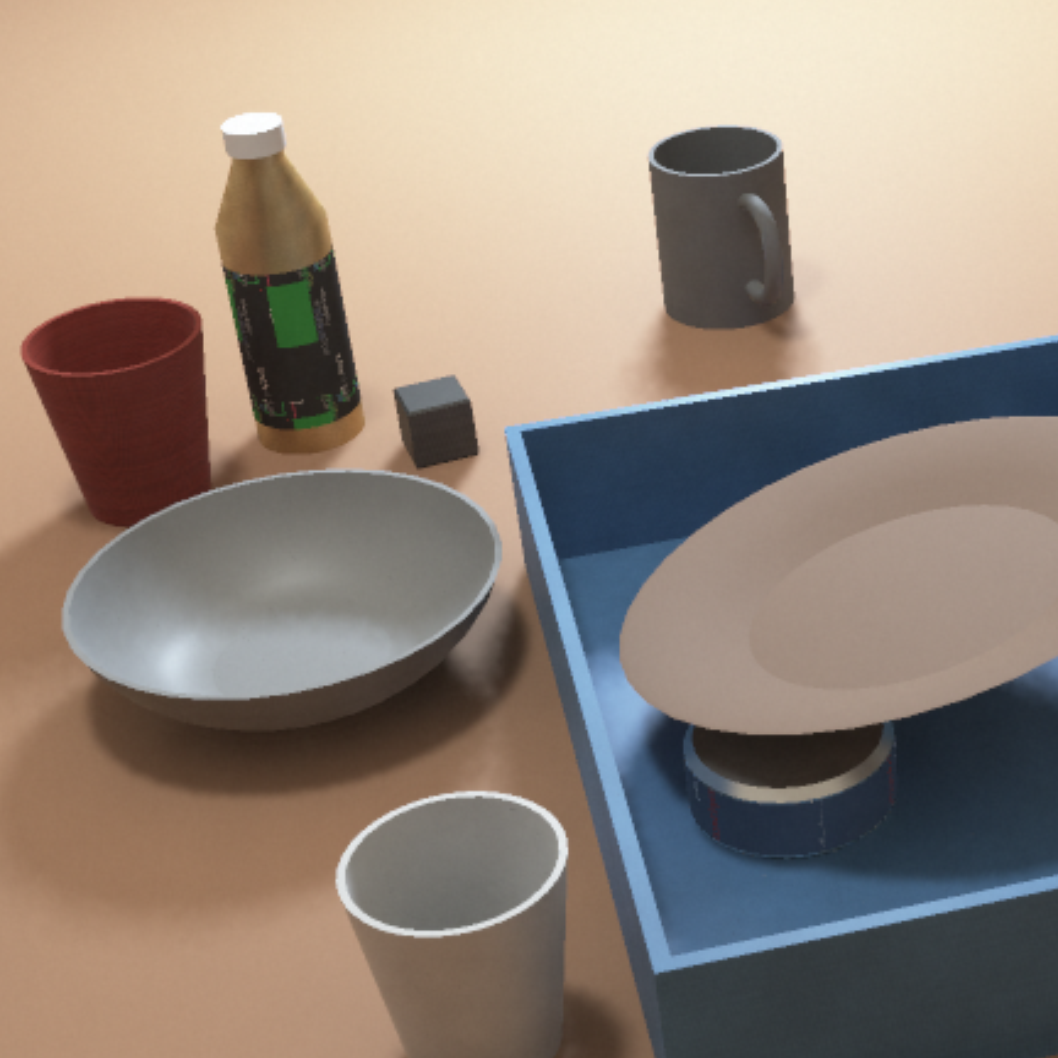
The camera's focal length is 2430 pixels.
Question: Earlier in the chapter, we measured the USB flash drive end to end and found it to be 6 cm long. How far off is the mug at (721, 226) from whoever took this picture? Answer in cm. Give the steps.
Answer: True size ≈ 12.0 cm
Edge pixels: (713, 125), (729, 326)
Apparent size = sqrt((729 - 713)^2 + (326 - 125)^2) = 202 px
Depth = focal length * true size / apparent size = 2430 * 12.0 / 202 = 144.4 cm
